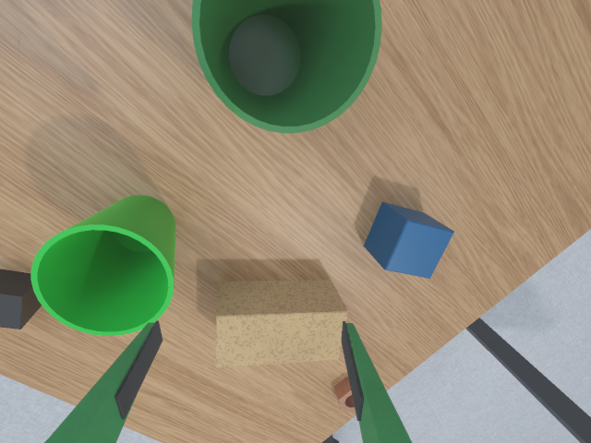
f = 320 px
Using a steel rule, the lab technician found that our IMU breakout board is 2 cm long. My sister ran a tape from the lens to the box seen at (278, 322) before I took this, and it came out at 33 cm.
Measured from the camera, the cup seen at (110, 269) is 29.3 cm away.
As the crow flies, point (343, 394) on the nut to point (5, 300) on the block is 42.1 cm.
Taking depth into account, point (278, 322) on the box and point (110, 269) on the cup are 17.3 cm apart.
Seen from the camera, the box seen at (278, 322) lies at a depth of 33 cm.
